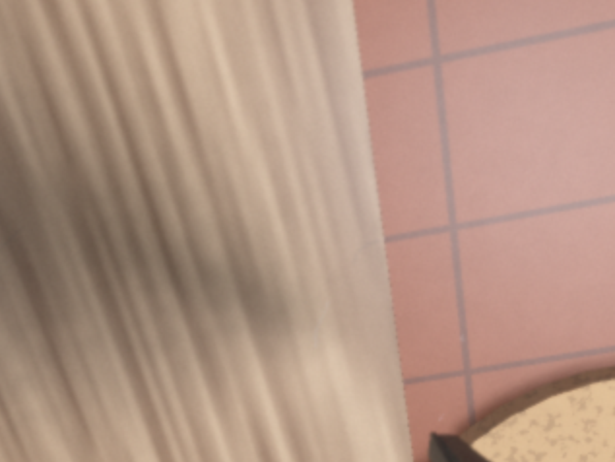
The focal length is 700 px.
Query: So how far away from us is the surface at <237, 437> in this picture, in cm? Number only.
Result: 14.3
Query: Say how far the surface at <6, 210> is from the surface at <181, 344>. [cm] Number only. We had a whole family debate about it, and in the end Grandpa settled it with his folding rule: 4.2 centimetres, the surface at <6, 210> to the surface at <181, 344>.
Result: 4.2
